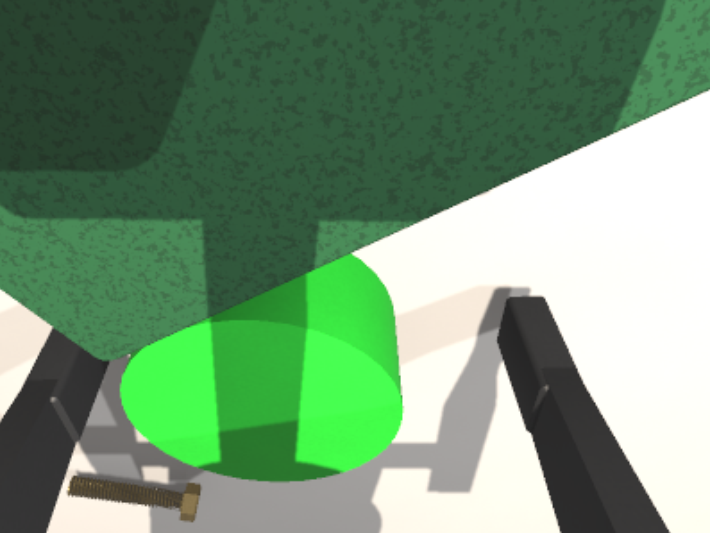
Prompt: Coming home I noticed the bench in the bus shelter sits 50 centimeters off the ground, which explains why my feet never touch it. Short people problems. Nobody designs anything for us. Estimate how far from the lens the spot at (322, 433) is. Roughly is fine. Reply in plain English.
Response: I'd say 11 centimeters.

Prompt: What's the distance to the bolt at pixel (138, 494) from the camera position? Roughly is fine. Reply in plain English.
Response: 16 centimeters or so.

